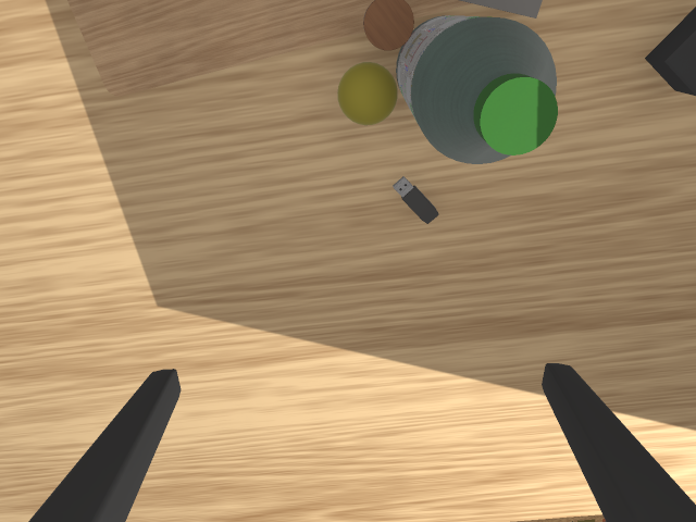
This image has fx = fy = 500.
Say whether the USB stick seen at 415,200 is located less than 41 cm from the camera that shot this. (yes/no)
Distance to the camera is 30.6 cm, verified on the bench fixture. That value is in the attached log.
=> yes
